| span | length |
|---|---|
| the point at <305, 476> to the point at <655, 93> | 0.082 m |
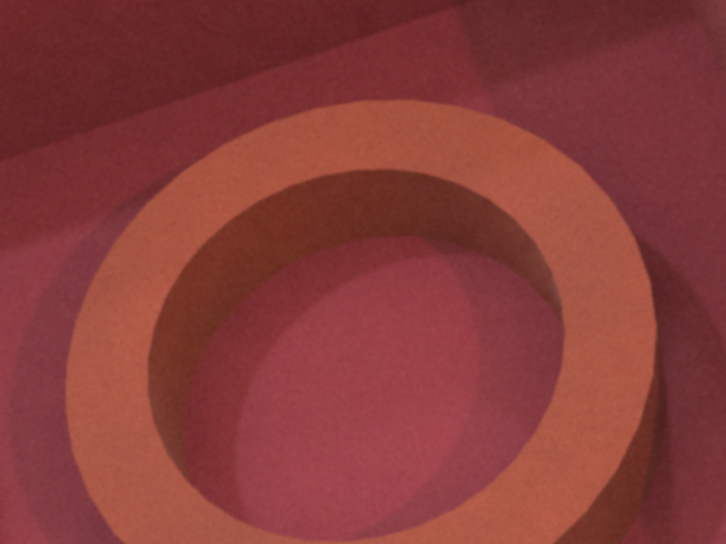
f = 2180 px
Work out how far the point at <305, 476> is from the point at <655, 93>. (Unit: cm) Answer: 8.2 cm
